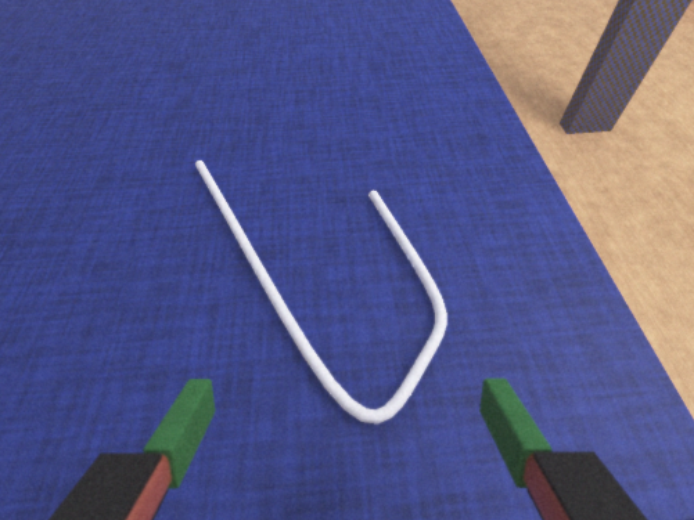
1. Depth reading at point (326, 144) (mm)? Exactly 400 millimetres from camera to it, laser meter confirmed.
400 millimetres.
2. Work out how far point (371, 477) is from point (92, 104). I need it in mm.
Roughly 499 millimetres.
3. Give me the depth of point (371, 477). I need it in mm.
Roughly 223 millimetres.
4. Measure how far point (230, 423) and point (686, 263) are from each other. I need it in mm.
Roughly 1959 millimetres.
